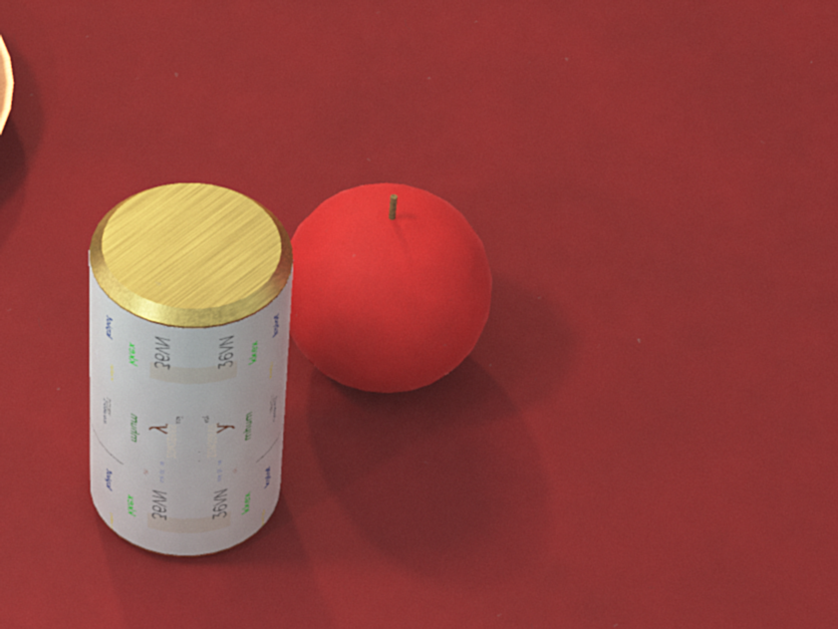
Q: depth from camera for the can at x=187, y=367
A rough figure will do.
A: 106 centimeters
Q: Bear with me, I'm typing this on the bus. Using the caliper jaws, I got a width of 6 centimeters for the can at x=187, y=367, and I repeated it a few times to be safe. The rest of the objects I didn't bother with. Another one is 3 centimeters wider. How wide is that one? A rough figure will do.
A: 9 centimeters
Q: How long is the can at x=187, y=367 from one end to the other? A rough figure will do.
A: 12 centimeters
